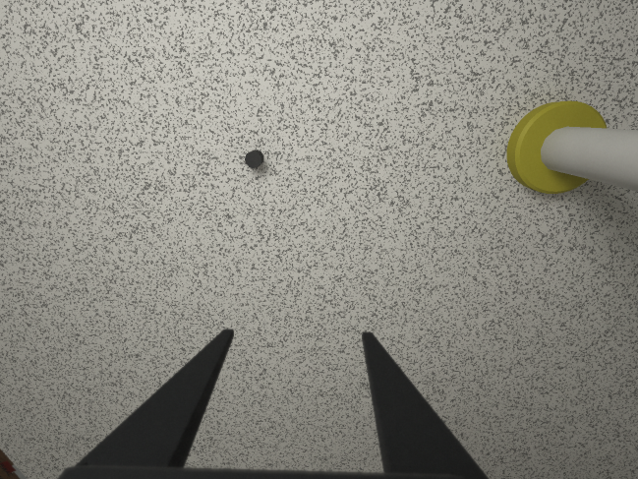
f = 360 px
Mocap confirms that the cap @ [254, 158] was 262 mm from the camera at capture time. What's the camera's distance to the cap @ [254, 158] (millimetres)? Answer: 262 mm.
